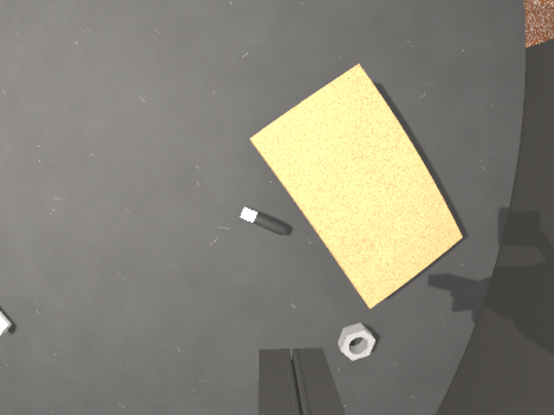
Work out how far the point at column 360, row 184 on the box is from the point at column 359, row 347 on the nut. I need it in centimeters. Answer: The straight-line distance between the point at column 360, row 184 on the box and the point at column 359, row 347 on the nut is 21.5 cm.
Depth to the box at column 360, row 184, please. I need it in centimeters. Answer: Measured from the camera, the box at column 360, row 184 is 31.3 cm away.
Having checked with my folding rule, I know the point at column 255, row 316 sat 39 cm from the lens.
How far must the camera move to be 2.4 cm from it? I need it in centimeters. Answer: Going by the figure you gave, it's 36.6 cm.
